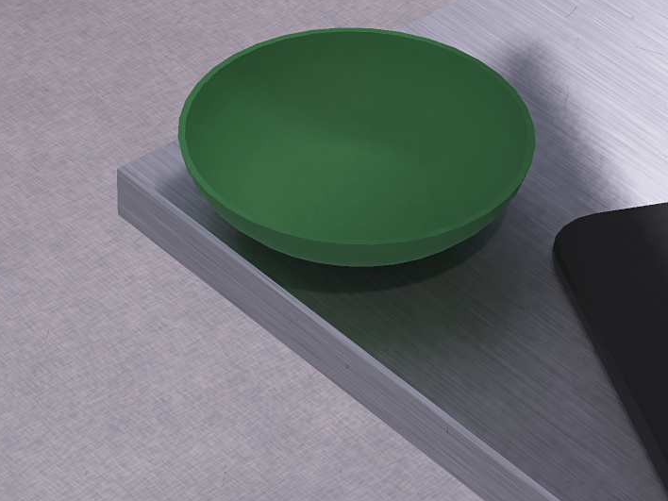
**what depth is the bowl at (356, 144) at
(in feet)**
4.7

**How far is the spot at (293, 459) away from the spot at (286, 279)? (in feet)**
3.4

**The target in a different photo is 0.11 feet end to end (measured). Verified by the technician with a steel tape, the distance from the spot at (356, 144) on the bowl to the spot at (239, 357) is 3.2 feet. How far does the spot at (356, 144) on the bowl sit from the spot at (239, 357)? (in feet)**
3.2

